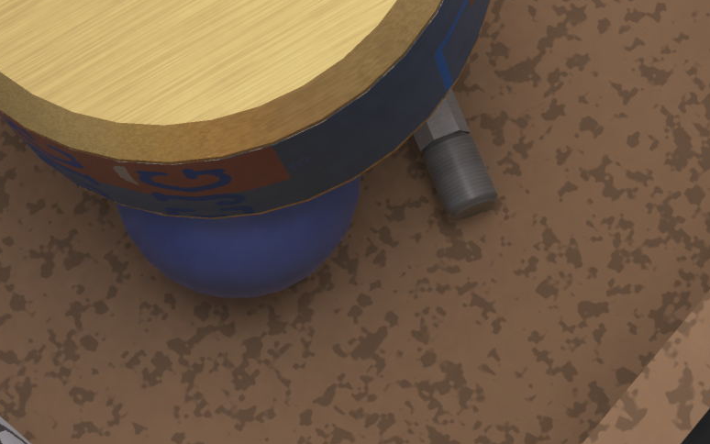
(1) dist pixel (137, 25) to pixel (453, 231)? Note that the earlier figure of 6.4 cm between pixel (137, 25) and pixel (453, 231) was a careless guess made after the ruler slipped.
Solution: The segment joining pixel (137, 25) and pixel (453, 231) has a length of 8.9 cm.
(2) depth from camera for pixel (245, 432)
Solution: The distance from the camera to pixel (245, 432) is 36.2 cm.
